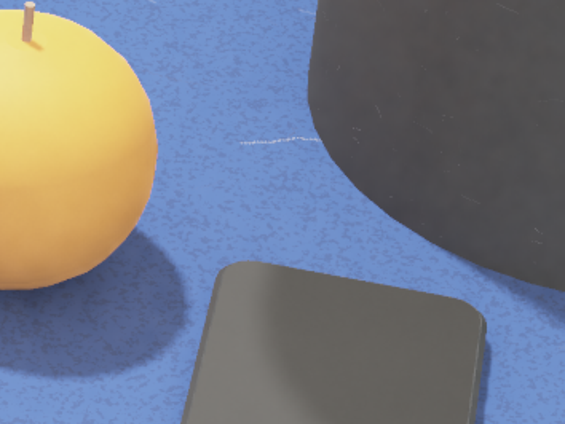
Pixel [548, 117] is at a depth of 87.1 cm.
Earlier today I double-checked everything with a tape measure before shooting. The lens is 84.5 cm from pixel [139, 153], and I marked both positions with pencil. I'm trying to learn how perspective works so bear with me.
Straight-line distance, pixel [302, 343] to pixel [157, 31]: 15.1 cm.
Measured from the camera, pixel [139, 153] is 84.5 cm away.
